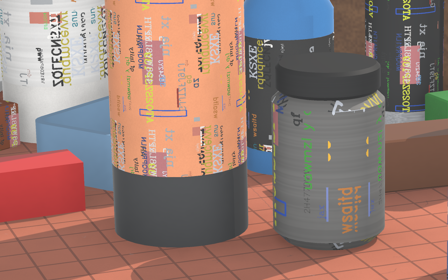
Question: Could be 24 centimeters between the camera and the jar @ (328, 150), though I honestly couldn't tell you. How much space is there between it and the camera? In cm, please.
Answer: Around 83 centimeters.

